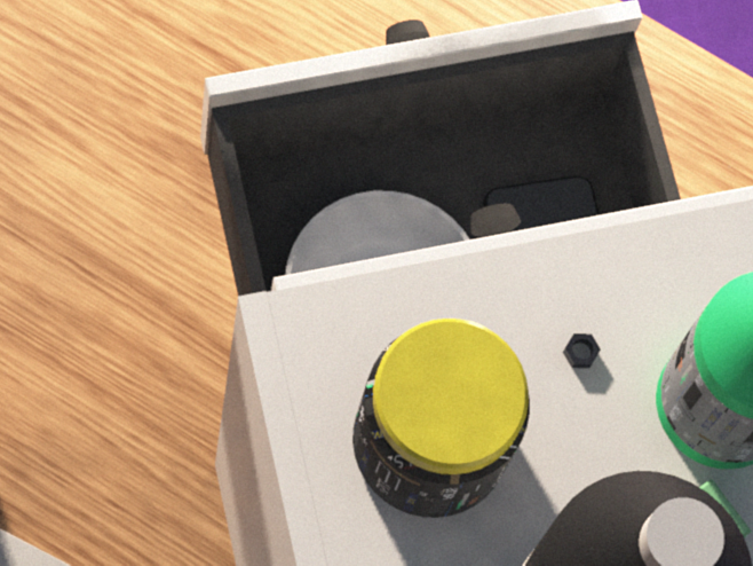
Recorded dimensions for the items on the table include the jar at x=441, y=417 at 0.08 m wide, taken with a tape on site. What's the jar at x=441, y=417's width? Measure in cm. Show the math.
Real span = 8.0 cm (as stated)
So the width is 8.0 cm.
